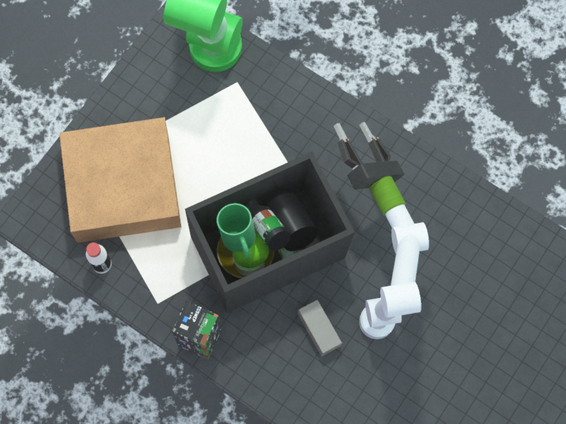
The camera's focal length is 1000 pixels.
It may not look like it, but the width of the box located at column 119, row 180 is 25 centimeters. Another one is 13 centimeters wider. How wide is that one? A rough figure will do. 38 centimeters.
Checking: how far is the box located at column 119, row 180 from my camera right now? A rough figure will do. About 231 centimeters.
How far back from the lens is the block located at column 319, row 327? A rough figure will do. About 227 centimeters.
